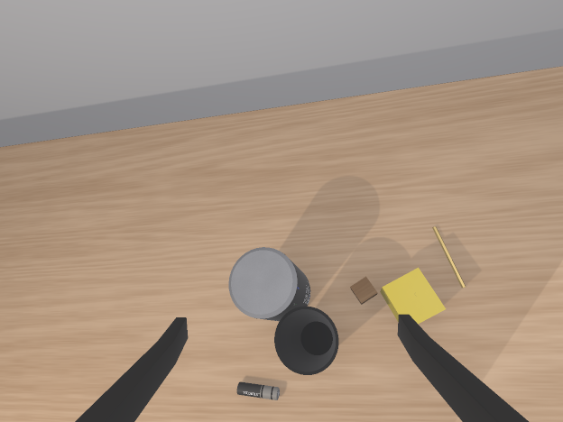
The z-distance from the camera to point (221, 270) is 50 cm.
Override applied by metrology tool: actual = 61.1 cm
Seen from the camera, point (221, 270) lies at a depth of 61.1 cm.
